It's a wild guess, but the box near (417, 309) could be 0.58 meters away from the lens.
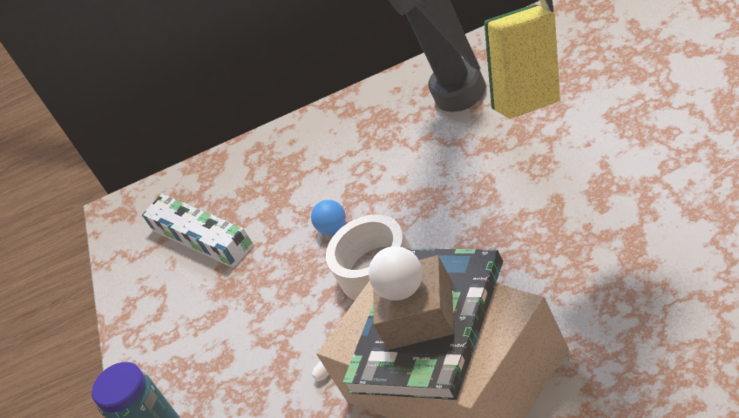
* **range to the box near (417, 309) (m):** 1.74
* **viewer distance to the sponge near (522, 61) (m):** 1.75
